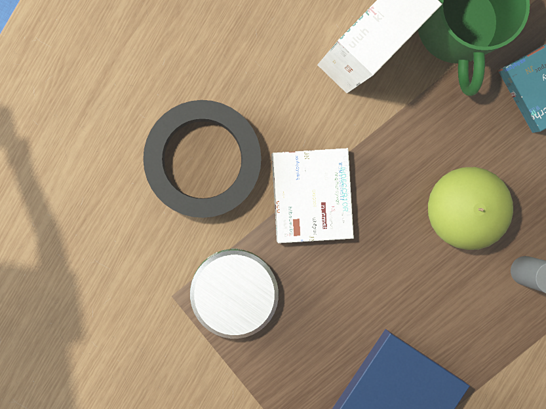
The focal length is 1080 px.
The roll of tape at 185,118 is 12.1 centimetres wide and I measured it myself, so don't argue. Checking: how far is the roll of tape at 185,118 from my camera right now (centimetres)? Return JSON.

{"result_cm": 110.9}

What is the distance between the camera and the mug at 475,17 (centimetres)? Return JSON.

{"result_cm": 115.6}

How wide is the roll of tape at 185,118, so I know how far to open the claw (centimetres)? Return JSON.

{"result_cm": 12.1}

